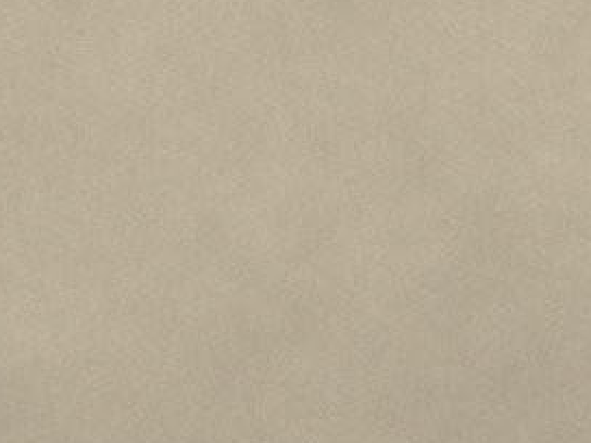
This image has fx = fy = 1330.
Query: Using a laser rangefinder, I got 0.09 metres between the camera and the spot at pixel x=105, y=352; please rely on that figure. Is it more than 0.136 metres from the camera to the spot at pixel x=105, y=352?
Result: no
